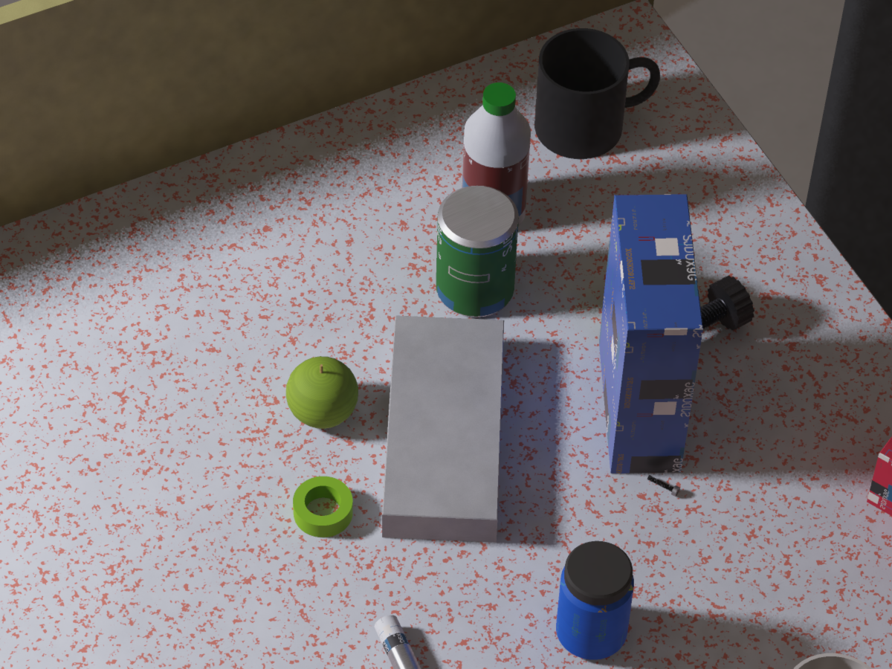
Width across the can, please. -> I'd estimate 0.07 meters.
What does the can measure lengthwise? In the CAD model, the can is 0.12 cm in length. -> That 0.12 cm doesn't fit this picture. I'd estimate 0.12 meters.
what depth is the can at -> Maybe 2.42 meters.
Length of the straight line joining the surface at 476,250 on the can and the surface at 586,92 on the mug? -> Approximately 0.23 meters.
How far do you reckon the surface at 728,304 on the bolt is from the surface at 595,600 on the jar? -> Looks like 0.39 meters.
